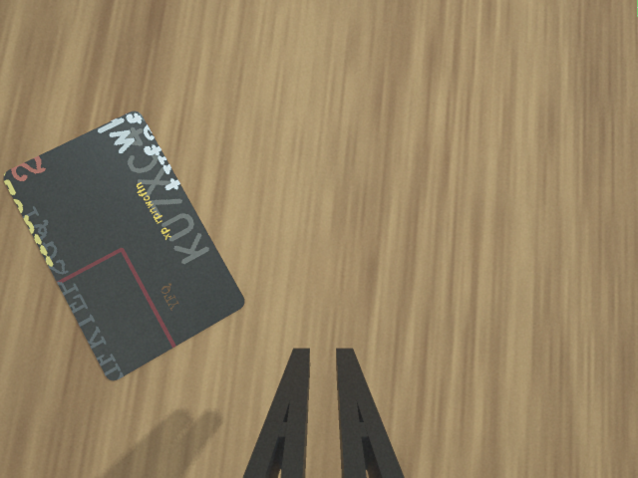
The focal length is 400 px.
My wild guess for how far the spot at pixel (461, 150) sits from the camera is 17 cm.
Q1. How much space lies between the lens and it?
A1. about 16.3 cm

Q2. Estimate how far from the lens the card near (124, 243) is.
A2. about 14.6 cm

